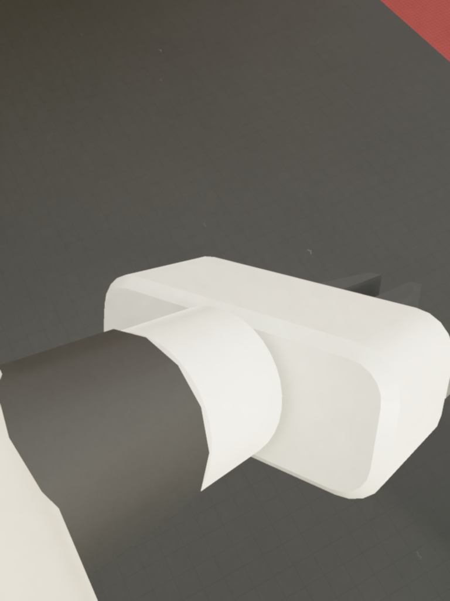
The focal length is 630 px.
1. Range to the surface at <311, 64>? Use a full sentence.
Along the camera's viewing axis, the surface at <311, 64> is 59.1cm out.
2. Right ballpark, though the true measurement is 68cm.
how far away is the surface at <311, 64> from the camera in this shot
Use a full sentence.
The z-distance from the camera to the surface at <311, 64> is 68cm.
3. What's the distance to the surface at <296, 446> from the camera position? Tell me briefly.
The camera depth at the surface at <296, 446> is 21.8cm.
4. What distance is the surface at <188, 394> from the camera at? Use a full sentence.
Along the camera's viewing axis, the surface at <188, 394> is 17.7cm out.
